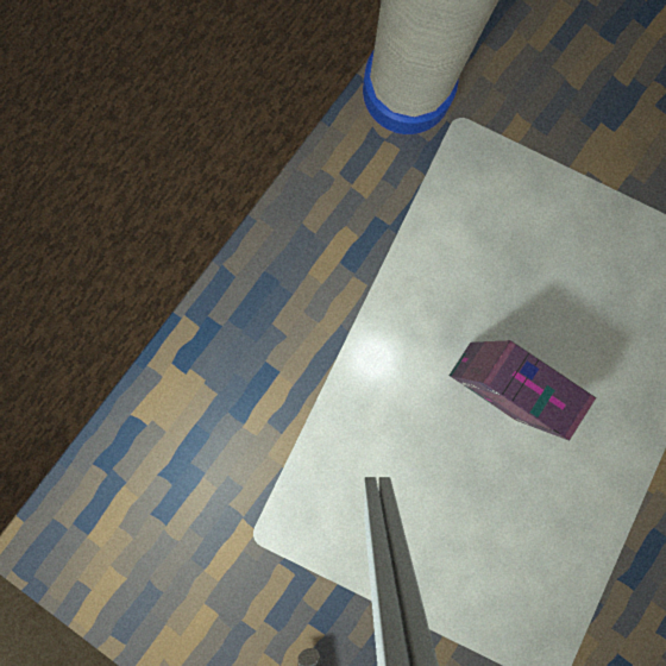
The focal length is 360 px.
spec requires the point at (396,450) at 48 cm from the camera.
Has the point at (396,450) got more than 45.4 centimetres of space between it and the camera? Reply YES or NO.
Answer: NO
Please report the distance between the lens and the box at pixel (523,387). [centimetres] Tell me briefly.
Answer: The camera is 26.8 centimetres from the box at pixel (523,387).
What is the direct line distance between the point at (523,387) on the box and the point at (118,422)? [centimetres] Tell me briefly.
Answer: Around 35.7 centimetres, point to point.
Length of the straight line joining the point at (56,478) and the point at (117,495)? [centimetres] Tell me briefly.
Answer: The distance is about 5.9 centimetres.
